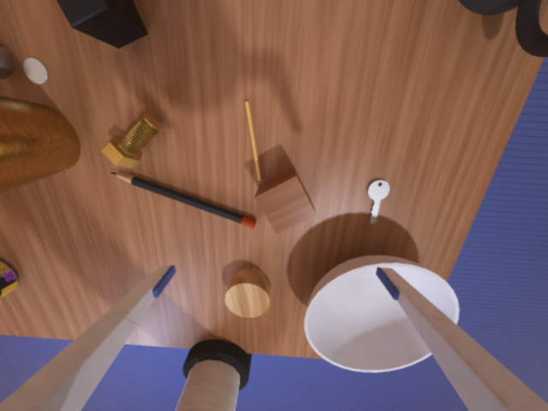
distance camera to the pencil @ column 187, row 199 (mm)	201
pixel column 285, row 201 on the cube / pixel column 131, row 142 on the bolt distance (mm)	136
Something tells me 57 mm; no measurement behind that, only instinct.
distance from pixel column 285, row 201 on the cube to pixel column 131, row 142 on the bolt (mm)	136
